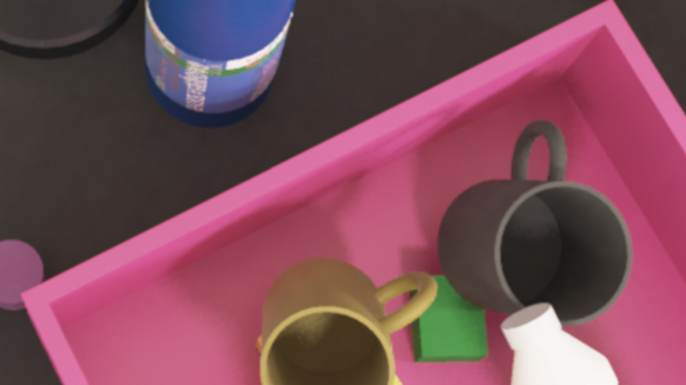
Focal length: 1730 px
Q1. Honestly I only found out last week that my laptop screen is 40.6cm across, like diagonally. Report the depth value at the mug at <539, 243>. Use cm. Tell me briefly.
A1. The range from the camera to the mug at <539, 243> is 108.6cm.

